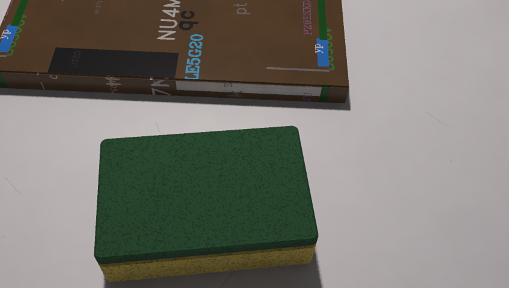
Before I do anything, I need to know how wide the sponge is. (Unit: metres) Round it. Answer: 0.07 metres.
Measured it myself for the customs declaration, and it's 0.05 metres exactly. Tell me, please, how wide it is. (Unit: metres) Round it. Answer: 0.05 metres.
